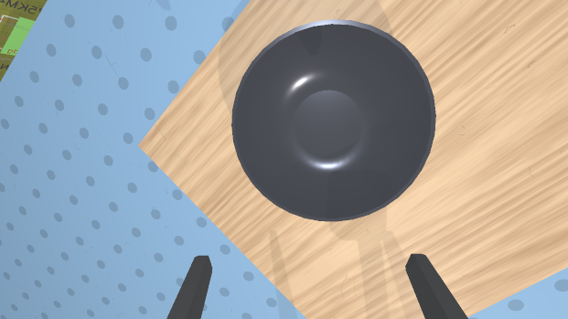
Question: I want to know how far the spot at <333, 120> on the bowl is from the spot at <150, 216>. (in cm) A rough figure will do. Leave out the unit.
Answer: 25

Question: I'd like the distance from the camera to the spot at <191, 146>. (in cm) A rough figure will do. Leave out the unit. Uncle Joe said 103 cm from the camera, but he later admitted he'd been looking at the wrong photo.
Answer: 26

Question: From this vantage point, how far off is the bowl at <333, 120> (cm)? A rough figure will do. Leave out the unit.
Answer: 22

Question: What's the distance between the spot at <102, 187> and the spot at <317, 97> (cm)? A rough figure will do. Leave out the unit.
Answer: 29

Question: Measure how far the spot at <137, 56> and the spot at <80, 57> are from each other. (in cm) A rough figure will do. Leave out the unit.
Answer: 7

